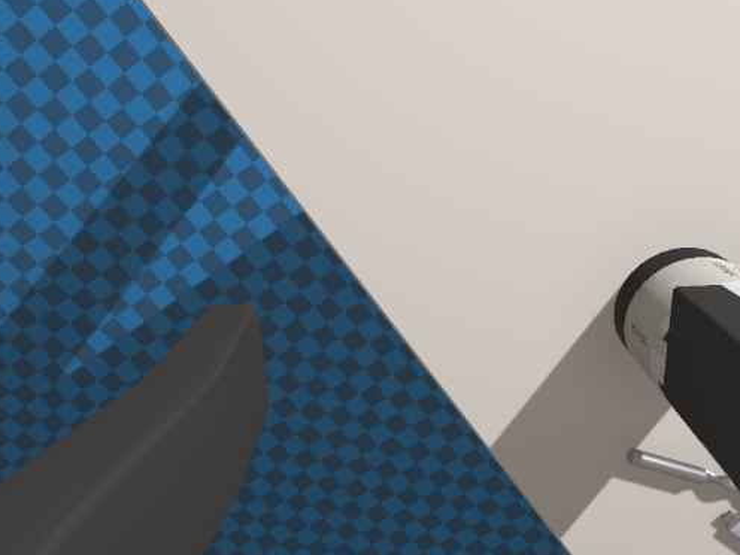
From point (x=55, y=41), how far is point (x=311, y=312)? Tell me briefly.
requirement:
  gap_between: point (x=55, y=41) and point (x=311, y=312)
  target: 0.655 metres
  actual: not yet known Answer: It comes to 0.647 metres.
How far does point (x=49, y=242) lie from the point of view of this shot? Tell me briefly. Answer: Somewhere near 1.105 metres.
